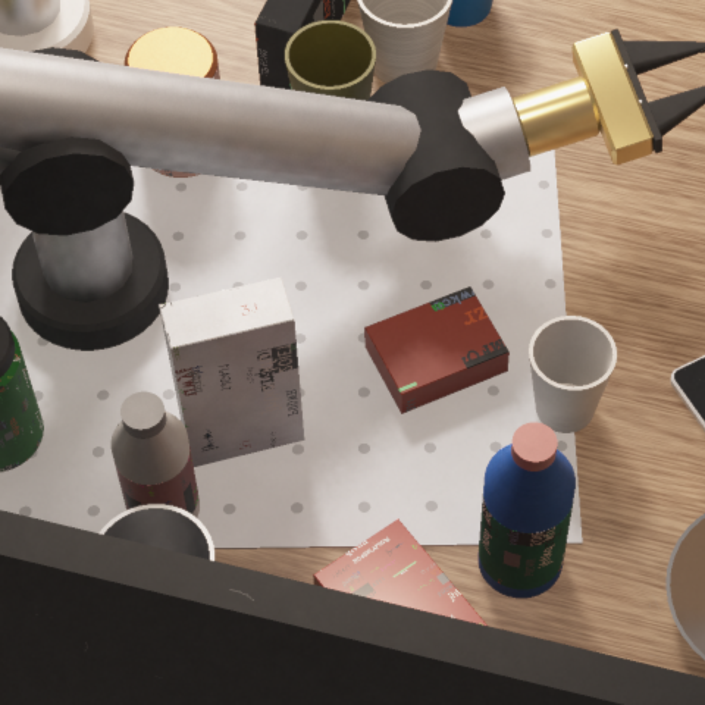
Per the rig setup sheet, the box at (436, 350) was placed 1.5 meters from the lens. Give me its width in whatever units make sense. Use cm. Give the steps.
Depth ~ 150.0 cm (as stated)
Opposite edges: (380, 371), (493, 326)
Apparent size = sqrt((493 - 380)**2 + (371 - 326)**2) = 122 px
Focal length ~ 1910 px
Physical size = depth * apparent size / focal length = 150.0 * 122 / 1910 = 9.6 cm
